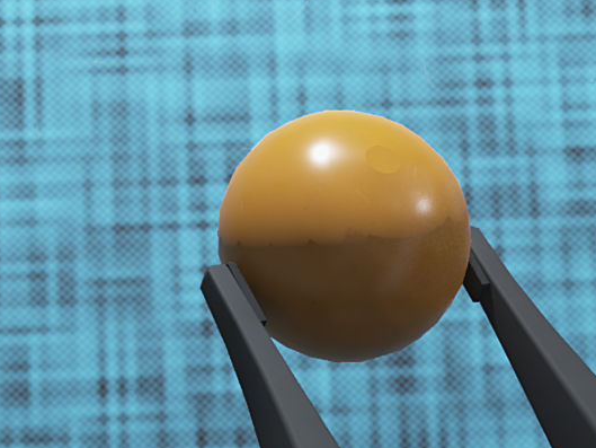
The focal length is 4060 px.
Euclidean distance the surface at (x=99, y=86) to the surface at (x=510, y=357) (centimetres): 22.8
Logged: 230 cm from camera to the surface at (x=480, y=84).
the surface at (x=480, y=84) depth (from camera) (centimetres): 230
